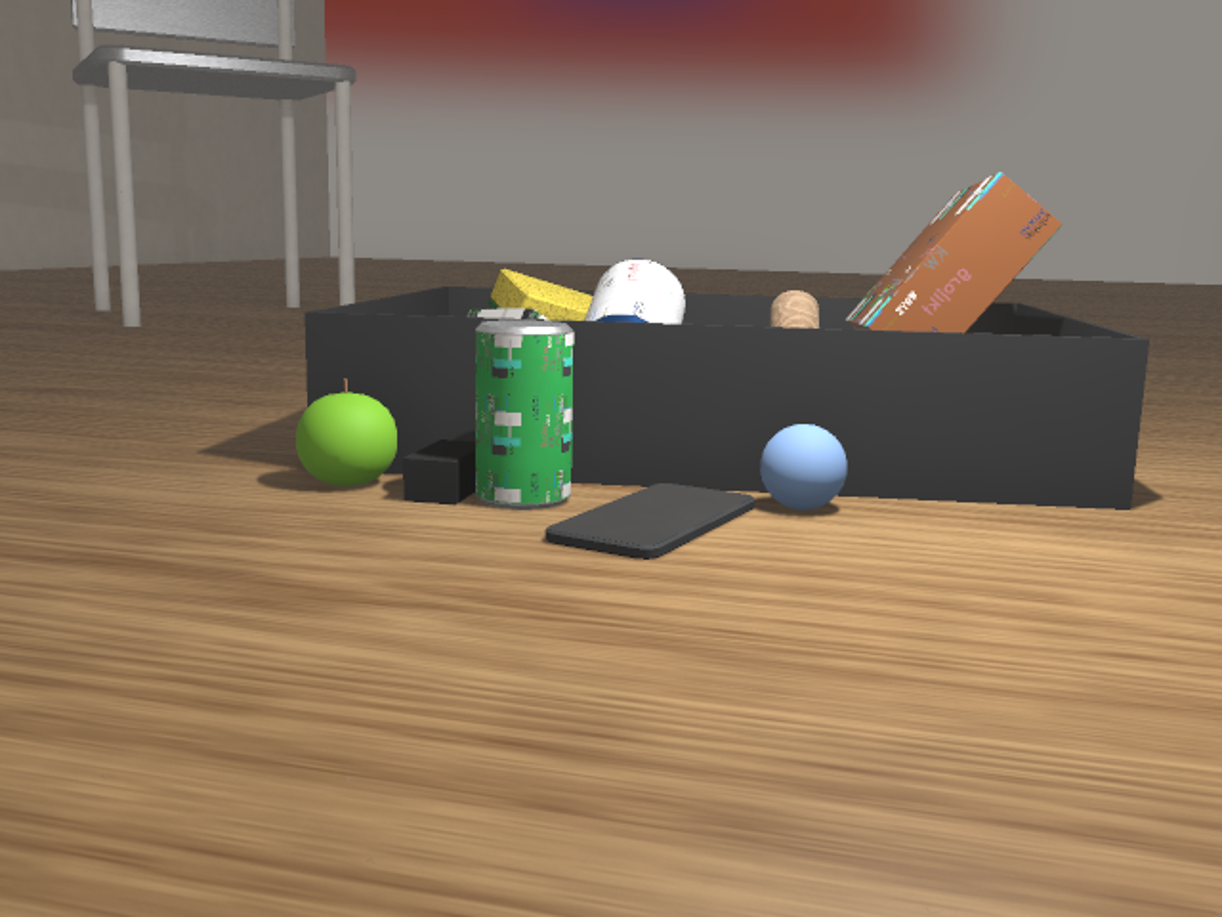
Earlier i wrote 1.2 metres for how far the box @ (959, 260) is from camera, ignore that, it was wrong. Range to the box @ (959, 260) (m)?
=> 0.938
